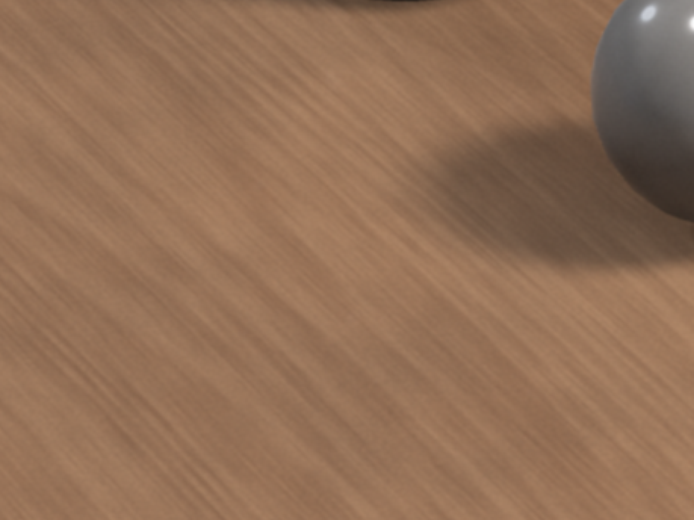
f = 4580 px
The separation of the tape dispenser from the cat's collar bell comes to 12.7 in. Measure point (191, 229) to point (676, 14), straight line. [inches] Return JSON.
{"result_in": 3.5}
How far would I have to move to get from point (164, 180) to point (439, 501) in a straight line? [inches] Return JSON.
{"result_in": 4}
